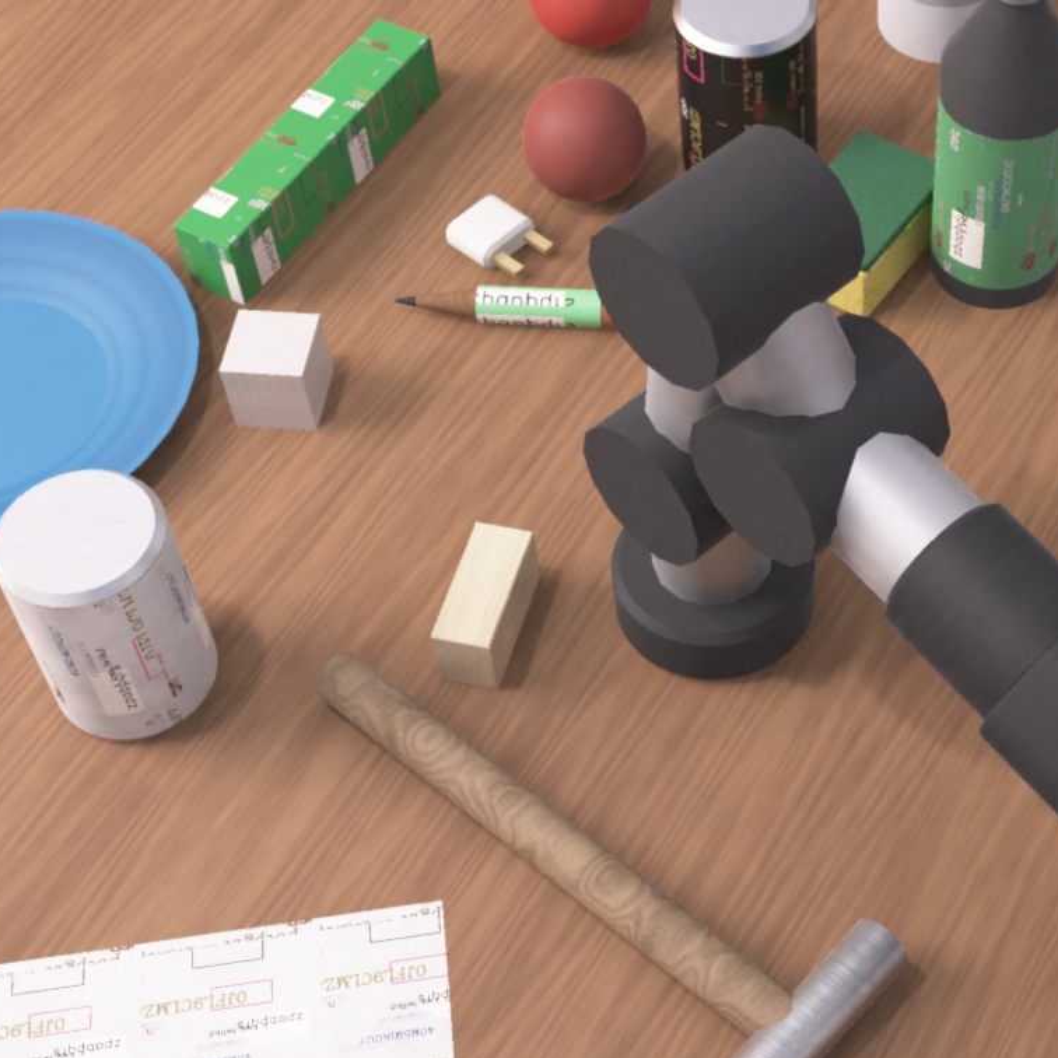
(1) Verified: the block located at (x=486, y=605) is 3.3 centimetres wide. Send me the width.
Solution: 3.3 centimetres.
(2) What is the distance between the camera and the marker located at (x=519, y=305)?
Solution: 102.8 centimetres.
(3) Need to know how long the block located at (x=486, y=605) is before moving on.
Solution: 6.6 centimetres.
